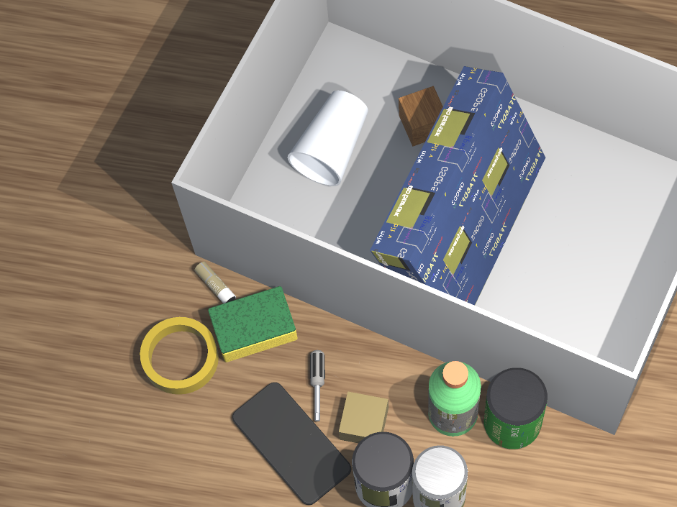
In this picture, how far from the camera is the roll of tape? 2.08 m
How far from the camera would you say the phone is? 2.03 m
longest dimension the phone 0.16 m
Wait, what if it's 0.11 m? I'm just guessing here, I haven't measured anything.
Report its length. 0.16 m
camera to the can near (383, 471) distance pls 1.91 m
